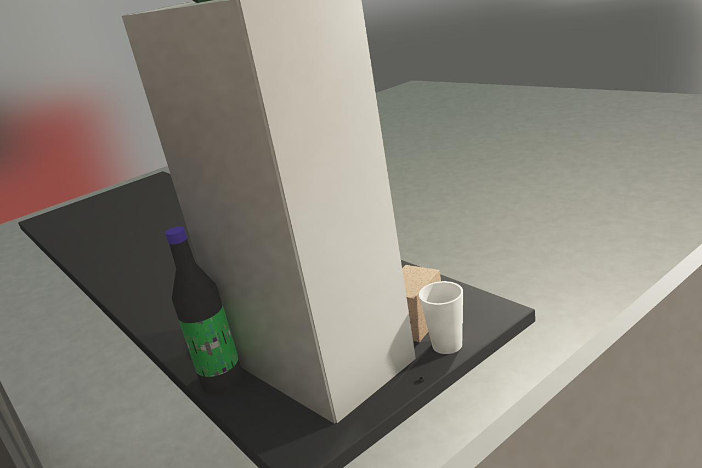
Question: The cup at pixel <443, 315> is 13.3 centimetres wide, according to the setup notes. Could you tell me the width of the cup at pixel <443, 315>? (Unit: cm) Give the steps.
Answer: Real size = 13.3 cm, as given
So the width is 13.3 cm.
